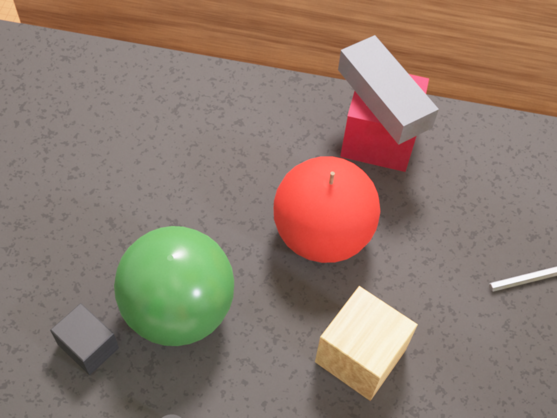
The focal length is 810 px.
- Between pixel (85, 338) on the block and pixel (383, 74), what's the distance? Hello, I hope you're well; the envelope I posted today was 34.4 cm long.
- 24.4 cm
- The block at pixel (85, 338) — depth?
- 45.9 cm
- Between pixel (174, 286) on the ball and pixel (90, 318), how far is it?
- 6.6 cm
